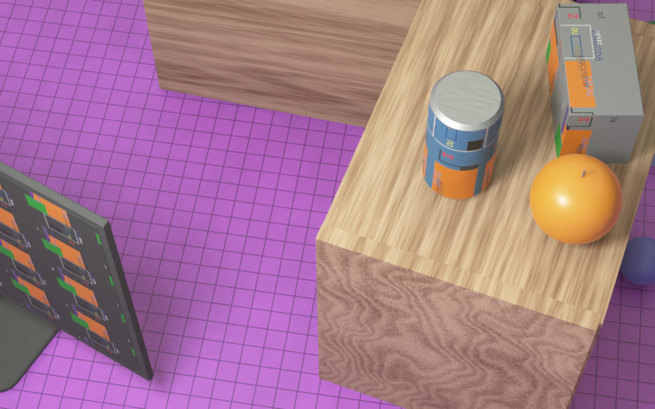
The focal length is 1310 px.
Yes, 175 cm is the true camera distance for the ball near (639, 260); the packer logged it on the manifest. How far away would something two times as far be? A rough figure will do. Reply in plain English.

That would be 350 cm.

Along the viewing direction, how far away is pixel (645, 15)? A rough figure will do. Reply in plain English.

The z-distance from the camera to pixel (645, 15) is 205 cm.

